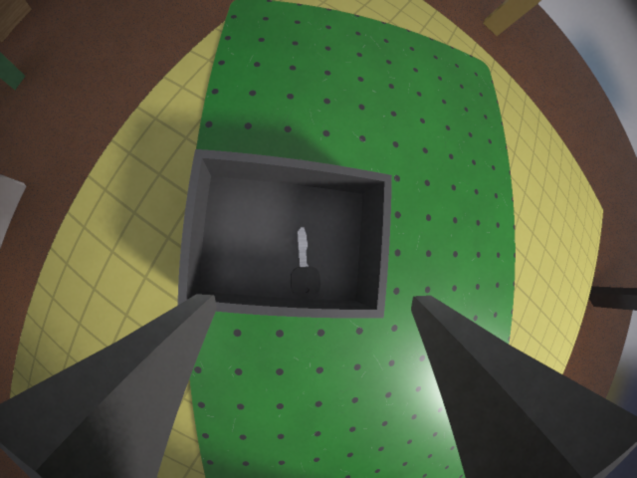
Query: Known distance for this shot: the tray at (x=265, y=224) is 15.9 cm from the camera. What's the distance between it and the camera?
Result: 15.9 cm
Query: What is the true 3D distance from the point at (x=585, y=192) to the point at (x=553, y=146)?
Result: about 9.6 cm
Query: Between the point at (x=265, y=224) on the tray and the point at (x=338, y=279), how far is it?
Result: about 5.4 cm
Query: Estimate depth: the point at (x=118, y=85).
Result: about 72.4 cm
